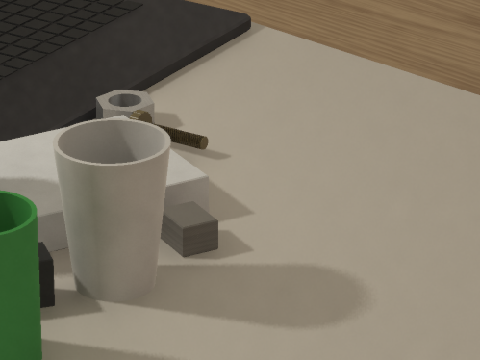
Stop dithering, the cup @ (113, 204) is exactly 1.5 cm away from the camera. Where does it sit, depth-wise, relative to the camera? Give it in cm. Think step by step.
1.5 cm can't be right, so I'll go by the picture.
Real span ≈ 6.2 cm
Edges: (63, 209), (163, 209)
Apparent span = 163 - 63 = 100 px
Focal length ≈ 2410 px
Depth = focal length * real span / apparent span = 2410 * 6.2 / 100 = 149.4 cm
